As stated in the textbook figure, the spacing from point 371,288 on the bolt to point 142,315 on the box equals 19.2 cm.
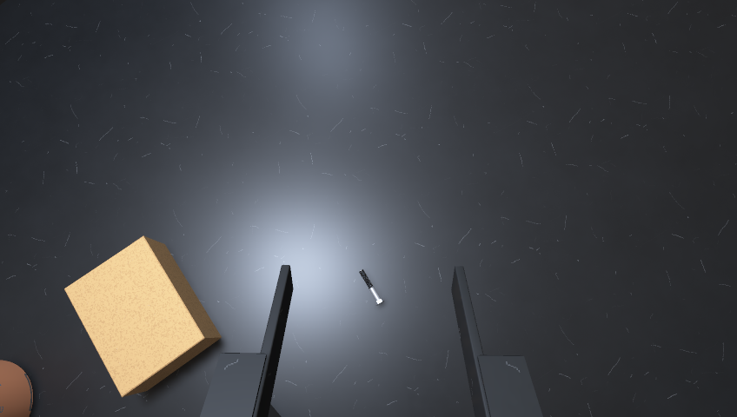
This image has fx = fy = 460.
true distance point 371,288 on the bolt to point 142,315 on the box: 19.2 cm
